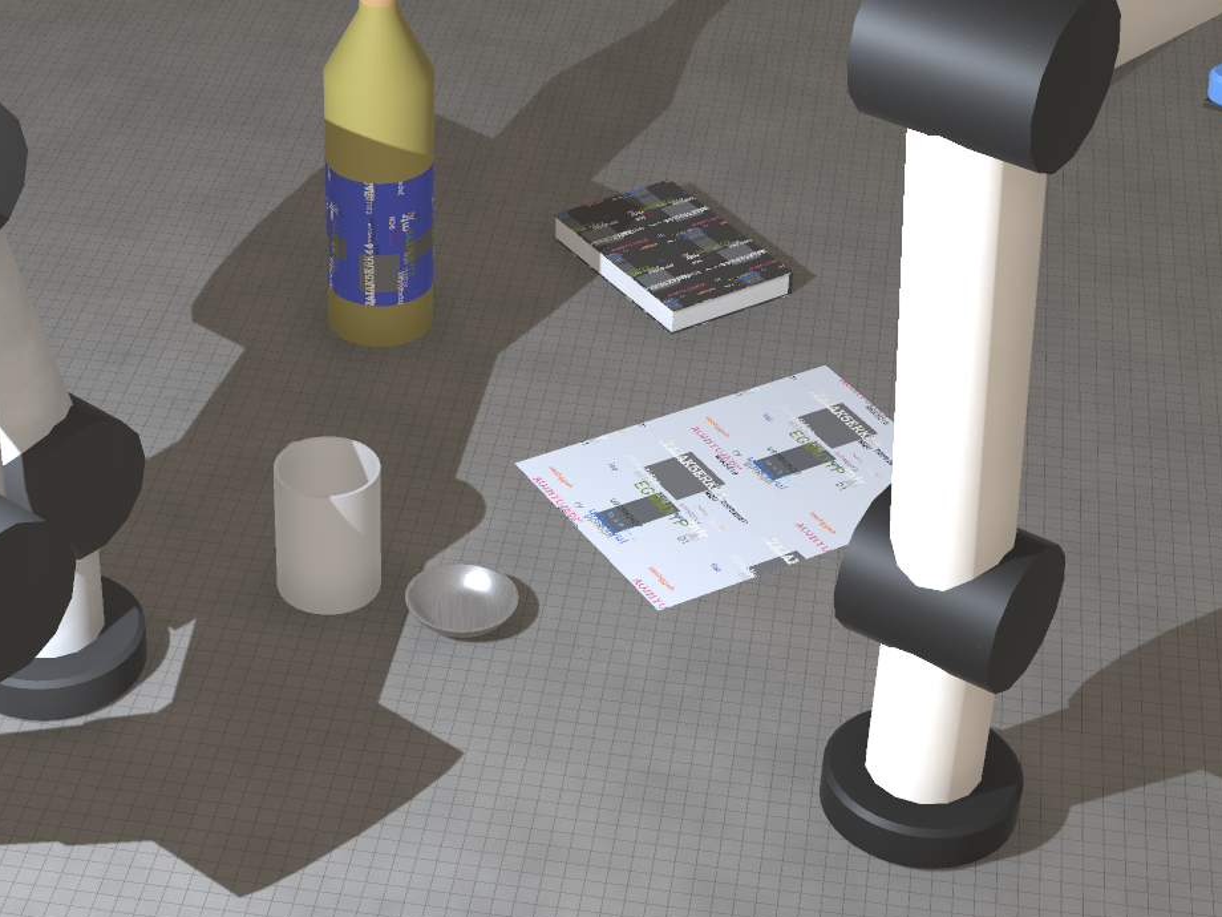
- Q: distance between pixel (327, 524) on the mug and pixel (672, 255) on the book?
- 0.55m
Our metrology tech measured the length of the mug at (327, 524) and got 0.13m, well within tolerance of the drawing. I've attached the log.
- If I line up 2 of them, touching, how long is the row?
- 0.26m
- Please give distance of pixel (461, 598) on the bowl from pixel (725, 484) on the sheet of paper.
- 0.26m
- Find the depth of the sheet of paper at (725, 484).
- 2.16m
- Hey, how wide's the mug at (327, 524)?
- 0.08m
